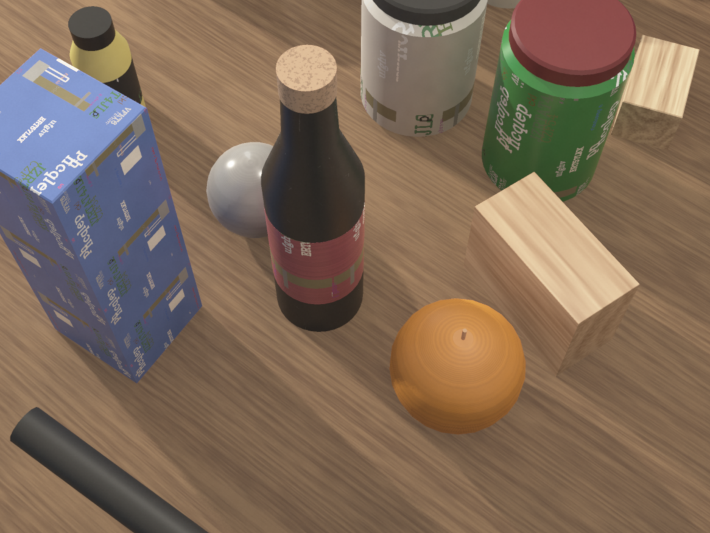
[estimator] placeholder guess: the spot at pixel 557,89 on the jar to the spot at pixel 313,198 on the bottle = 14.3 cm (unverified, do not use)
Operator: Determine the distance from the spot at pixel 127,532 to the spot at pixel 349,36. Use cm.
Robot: about 42.7 cm
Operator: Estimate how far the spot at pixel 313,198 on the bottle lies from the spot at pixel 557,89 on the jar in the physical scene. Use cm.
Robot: about 18.1 cm
